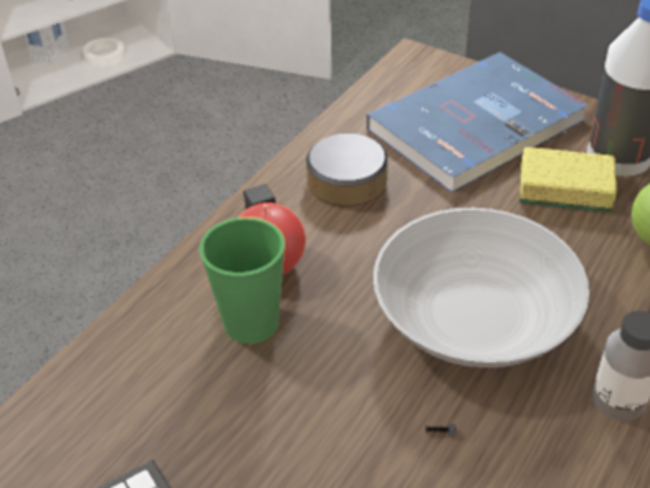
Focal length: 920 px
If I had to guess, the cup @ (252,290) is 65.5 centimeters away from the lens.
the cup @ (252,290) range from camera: 75.6 centimeters
